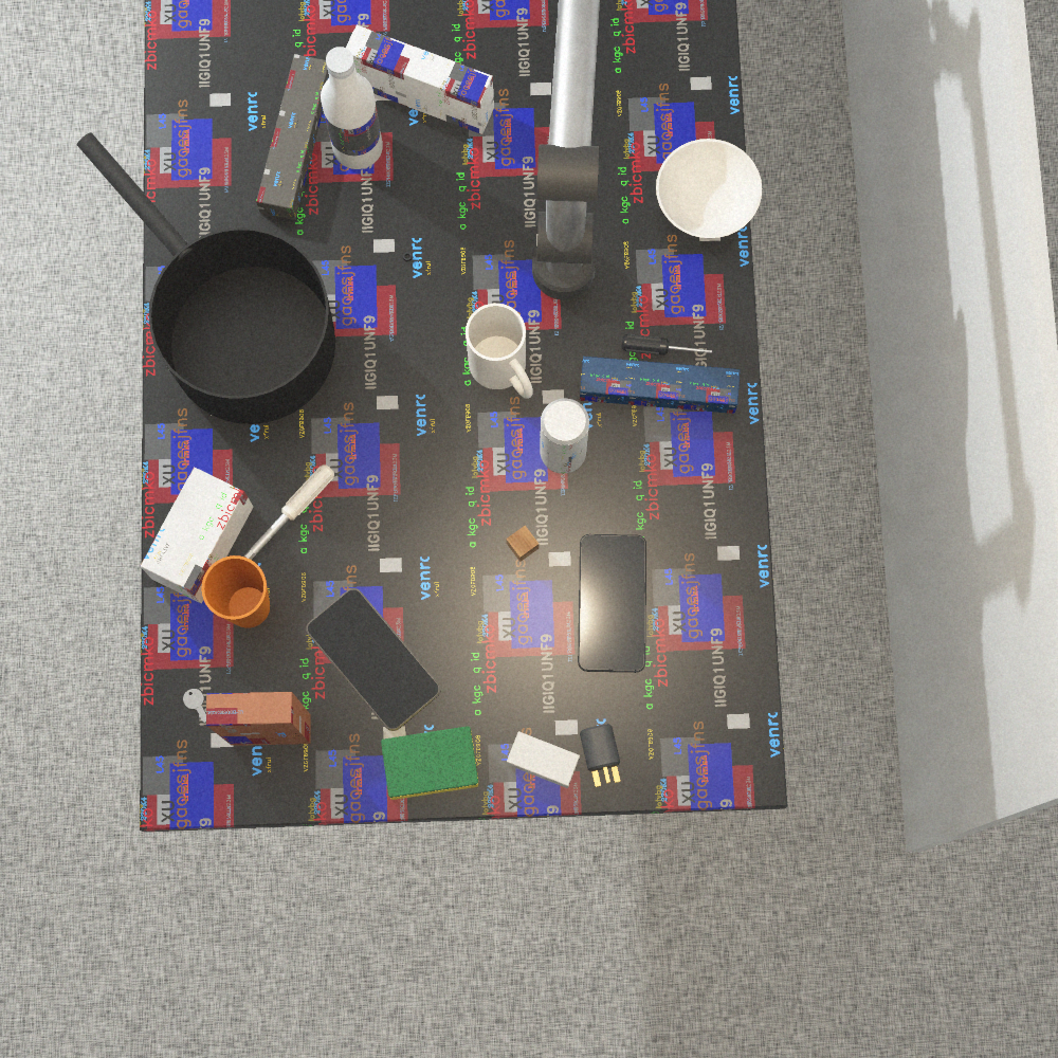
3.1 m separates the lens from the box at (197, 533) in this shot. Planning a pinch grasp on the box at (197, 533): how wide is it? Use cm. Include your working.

Distance ≈ 310.0 cm (as stated)
Edge pixels: (166, 517), (228, 551)
Span in pixels = √((228 − 166)² + (551 − 517)²) = 71 px
Focal length ≈ 2040 px
True span = distance × span in pixels ÷ focal length = 310.0 × 71 ÷ 2040 = 10.8 cm
